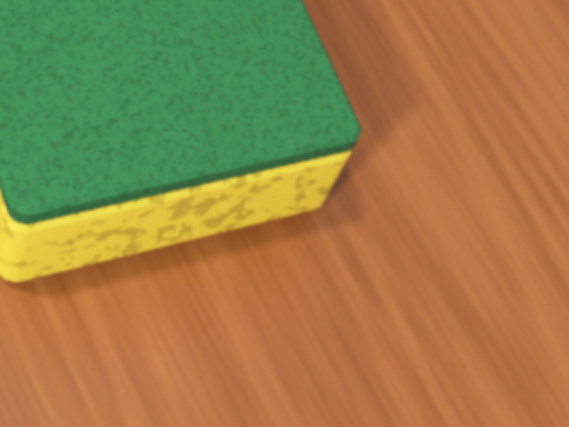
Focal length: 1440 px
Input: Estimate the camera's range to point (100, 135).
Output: 27.2 cm or so.
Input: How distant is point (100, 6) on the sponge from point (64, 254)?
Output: ~4.9 cm
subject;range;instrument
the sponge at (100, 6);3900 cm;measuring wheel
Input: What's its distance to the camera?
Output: 3900 cm can't be right. It looks like about 28.6 cm.
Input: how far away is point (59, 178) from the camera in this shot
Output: That's 26.6 cm.
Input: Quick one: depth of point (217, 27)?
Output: It's about 29 cm away.
